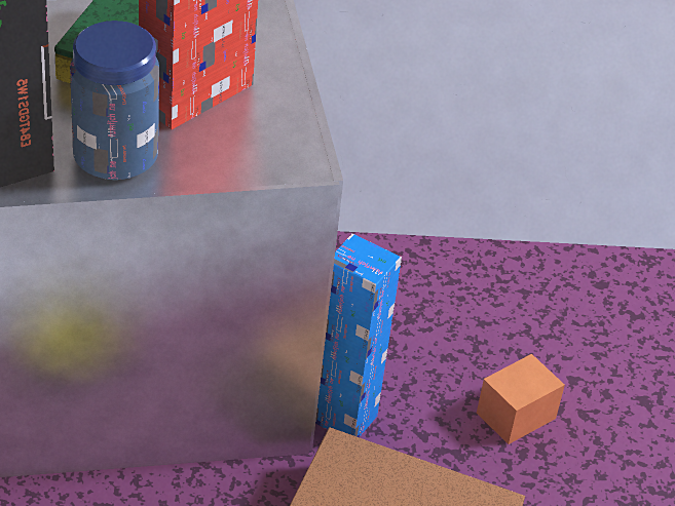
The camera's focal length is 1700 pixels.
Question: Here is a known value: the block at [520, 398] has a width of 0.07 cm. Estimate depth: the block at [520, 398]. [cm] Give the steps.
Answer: 0.07 cm can't be right, so I'll go by the picture.
Physical span ≈ 7.0 cm
Edge pixels: (483, 418), (557, 378)
Span in the image = √((557 - 483)² + (418 - 378)²) = 84 px
Distance = focal length · physical span / span in the image = 1700 · 7.0 / 84 = 141.7 cm
